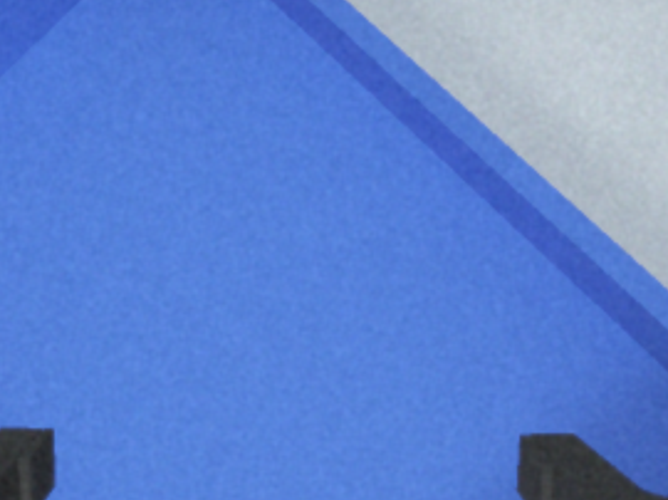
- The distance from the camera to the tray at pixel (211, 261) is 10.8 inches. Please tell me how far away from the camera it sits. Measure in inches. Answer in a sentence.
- That's 10.8 inches.
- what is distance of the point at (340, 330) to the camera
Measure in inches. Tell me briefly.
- Depth: 10.4 inches.
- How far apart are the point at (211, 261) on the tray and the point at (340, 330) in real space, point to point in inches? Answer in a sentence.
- I get 2 inches.
